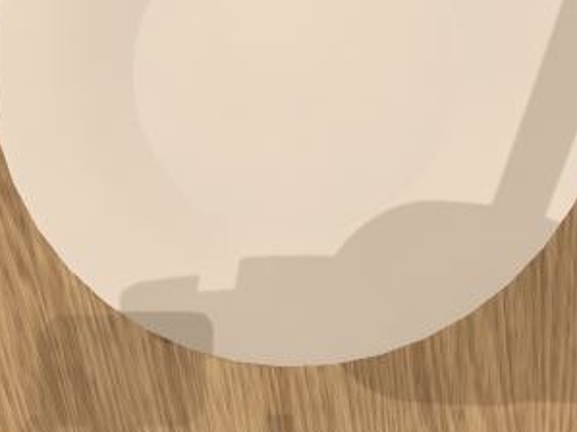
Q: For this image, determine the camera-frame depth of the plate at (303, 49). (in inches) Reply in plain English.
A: The depth is 9.9 inches.
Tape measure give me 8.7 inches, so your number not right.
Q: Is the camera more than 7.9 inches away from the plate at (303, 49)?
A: yes
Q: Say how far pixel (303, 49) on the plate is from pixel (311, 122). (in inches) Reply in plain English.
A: It comes to 0.8 inches.
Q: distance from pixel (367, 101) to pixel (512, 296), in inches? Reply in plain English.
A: I get 3 inches.
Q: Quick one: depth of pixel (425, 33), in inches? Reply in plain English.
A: 8.7 inches from the camera.
